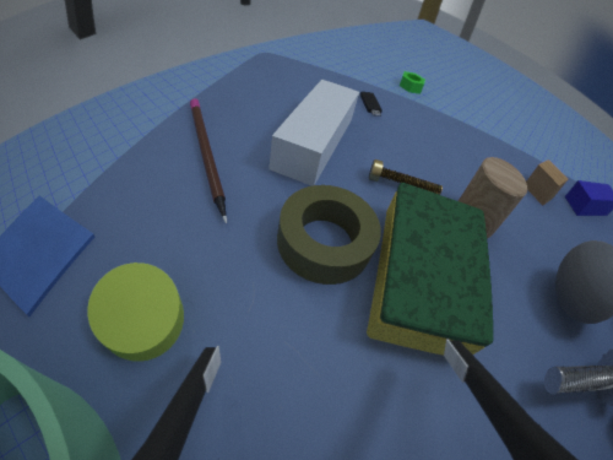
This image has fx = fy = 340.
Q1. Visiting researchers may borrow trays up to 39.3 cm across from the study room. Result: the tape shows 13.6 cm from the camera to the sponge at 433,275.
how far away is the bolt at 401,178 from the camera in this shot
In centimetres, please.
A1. 19.4 centimeters

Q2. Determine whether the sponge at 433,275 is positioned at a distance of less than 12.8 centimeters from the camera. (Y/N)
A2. N

